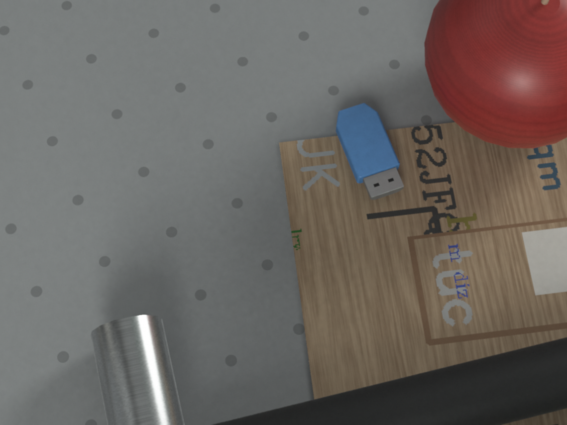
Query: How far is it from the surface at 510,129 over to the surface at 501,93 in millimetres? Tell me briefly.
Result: About 17 millimeters apart.
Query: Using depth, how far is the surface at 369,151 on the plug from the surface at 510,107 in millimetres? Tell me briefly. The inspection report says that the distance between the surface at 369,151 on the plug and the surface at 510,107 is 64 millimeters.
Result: Straight line: 64 millimeters.
